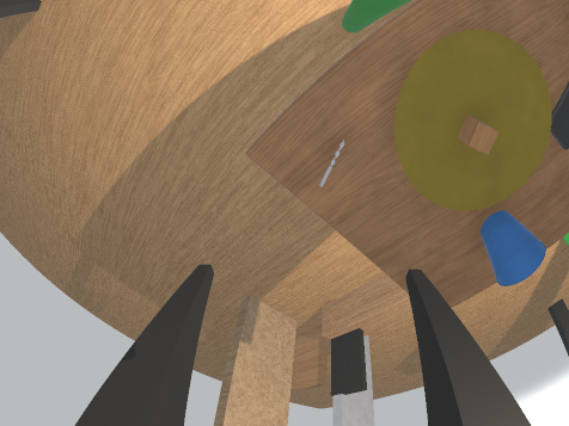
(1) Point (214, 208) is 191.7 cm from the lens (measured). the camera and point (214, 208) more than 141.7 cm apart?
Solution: Yes
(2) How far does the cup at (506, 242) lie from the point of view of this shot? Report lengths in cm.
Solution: 31.4 cm
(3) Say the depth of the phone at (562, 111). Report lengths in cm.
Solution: 21.8 cm
